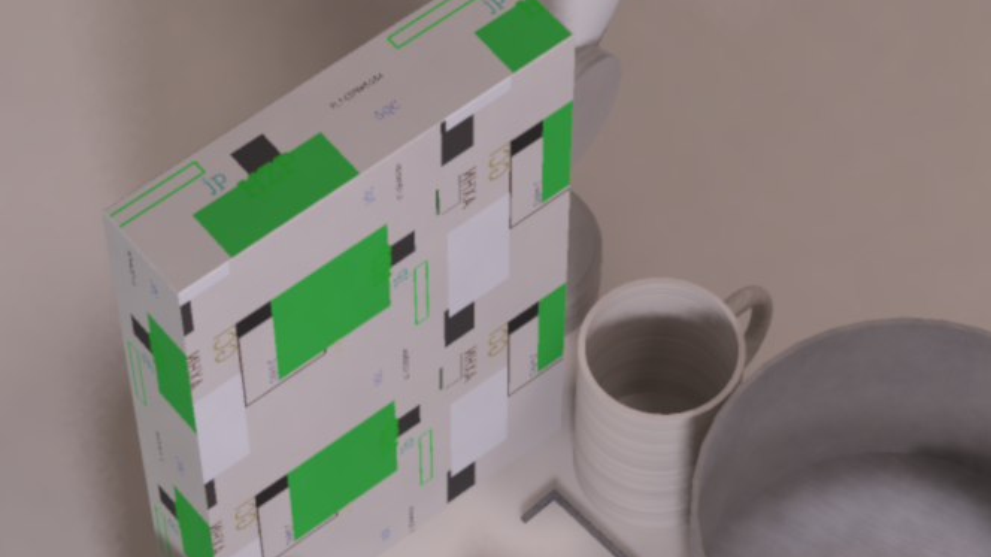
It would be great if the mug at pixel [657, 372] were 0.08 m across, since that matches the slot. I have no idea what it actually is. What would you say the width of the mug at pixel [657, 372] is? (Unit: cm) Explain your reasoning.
Distance ~ 159.2 cm
Edges: (578, 359), (715, 414)
Apparent size = sqrt((715 - 578)**2 + (414 - 359)**2) = 148 px
Focal length ~ 3550 px
Actual size = distance * apparent size / focal length = 159.2 * 148 / 3550 = 6.6 cm
